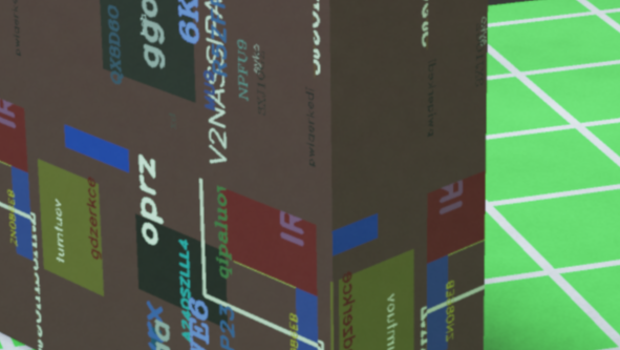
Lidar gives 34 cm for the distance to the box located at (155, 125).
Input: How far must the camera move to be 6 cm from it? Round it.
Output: 28 cm
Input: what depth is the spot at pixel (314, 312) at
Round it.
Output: ~33 cm
